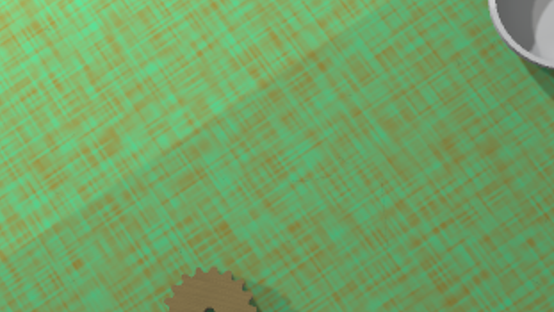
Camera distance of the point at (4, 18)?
The camera is 0.477 m from the point at (4, 18).

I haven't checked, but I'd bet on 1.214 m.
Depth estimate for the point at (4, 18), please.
It's about 0.477 m away.

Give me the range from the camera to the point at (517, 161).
Close to 0.467 m.

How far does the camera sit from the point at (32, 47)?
The camera is 0.473 m from the point at (32, 47).

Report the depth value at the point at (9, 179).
Roughly 0.455 m.

